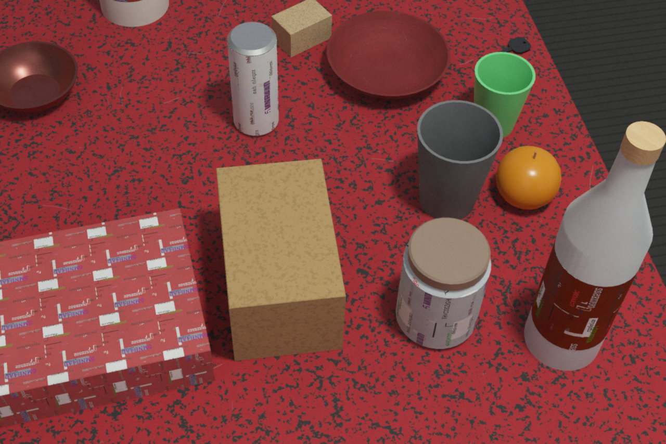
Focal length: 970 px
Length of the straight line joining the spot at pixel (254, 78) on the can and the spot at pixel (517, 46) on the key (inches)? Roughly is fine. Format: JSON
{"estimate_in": 15}
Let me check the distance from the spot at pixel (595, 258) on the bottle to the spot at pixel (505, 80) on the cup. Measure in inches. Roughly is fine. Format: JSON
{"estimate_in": 15}
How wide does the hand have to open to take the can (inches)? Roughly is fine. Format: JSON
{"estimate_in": 2}
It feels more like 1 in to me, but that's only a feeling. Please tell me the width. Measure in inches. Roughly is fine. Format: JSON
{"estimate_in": 2}
